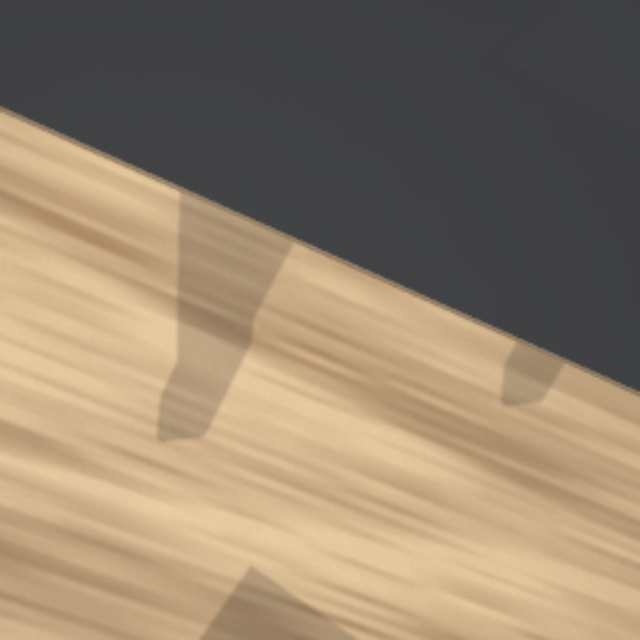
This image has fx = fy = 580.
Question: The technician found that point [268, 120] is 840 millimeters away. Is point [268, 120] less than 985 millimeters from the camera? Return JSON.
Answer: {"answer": true}

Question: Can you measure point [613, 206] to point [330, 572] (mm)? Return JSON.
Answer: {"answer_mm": 960}

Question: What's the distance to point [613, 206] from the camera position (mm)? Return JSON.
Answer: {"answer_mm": 942}

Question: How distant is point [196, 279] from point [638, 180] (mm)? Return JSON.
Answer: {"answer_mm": 998}

